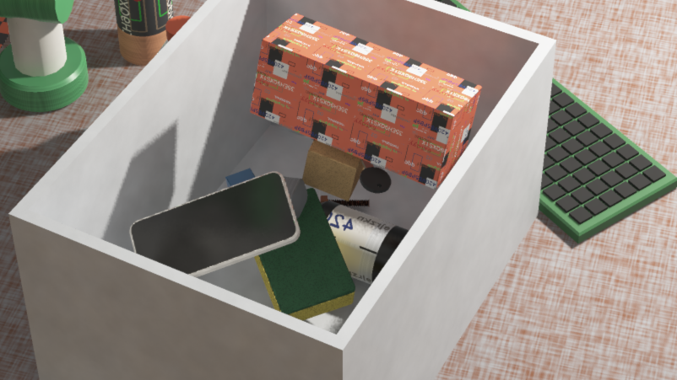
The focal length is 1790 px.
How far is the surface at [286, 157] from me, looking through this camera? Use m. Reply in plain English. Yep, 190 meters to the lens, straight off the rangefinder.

About 1.77 meters, going by the photo. Is 190 meters a typo?

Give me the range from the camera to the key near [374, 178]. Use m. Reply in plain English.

Close to 1.53 meters.

